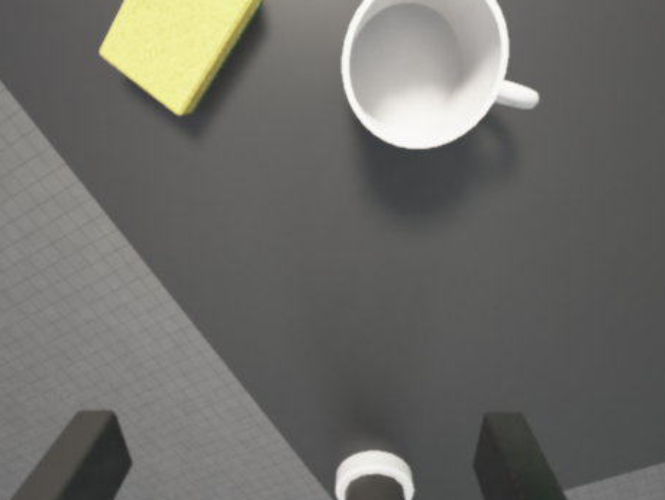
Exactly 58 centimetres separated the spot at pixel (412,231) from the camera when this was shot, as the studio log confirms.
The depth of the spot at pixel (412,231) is 58 centimetres.
